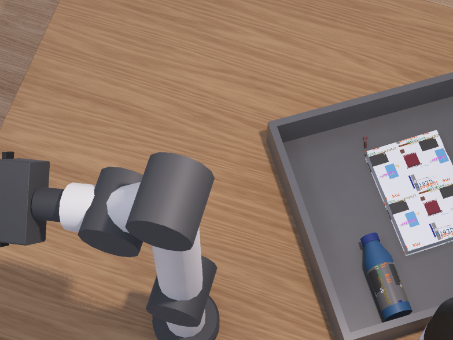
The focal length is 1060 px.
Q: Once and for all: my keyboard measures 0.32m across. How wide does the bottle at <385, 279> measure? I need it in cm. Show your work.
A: Depth: about 172.3 cm
Endpoints: (370, 281), (397, 271)
Span in the image = sqrt((397 - 370)^2 + (281 - 271)^2) = 29 px
Real span = depth * span in the image / focal length = 172.3 * 29 / 1060 = 4.7 cm
